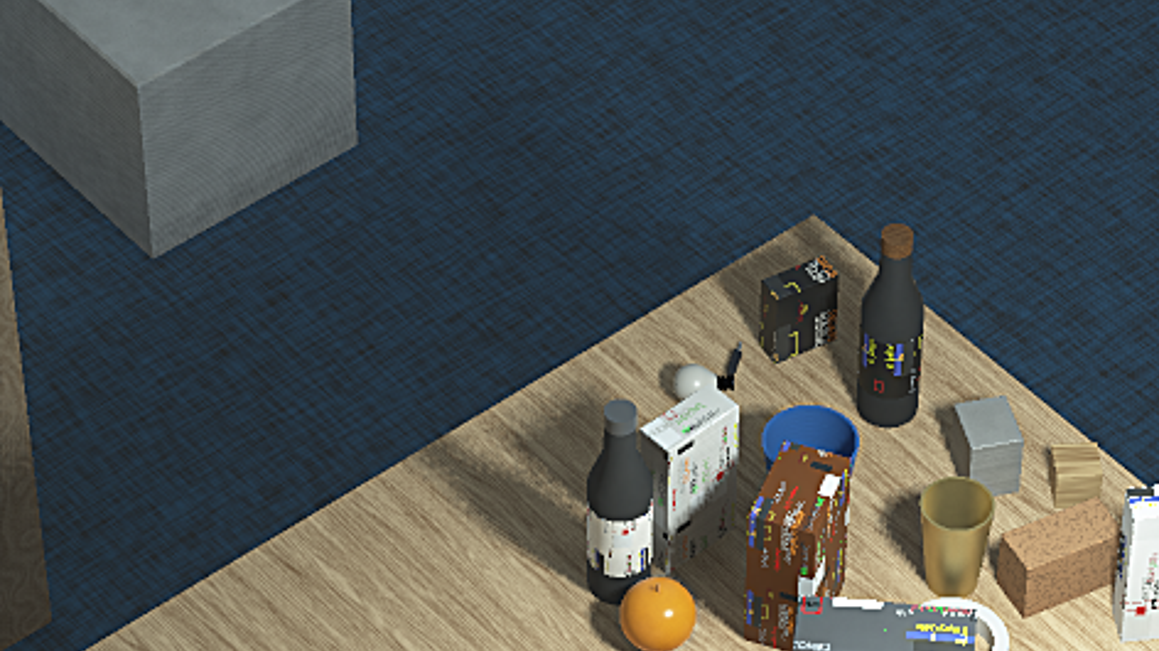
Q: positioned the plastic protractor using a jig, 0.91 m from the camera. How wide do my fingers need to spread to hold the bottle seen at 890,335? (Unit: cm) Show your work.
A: Distance from the camera: about 488.7 cm
Edge pixels: (860, 323), (921, 327)
Size in the image = sqrt((921 - 860)^2 + (327 - 323)^2) = 61 px
Focal length: about 5190 px
Physical size = distance from the camera * size in the image / focal length = 488.7 * 61 / 5190 = 5.7 cm
